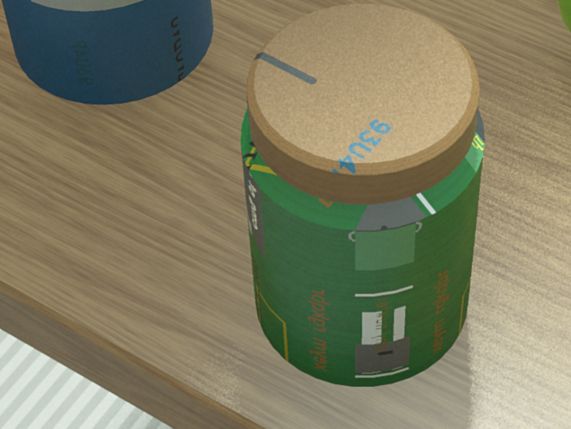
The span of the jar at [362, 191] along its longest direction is 107 millimetres.
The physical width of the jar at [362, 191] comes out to 60 millimetres.
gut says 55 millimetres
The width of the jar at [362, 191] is 60 millimetres.
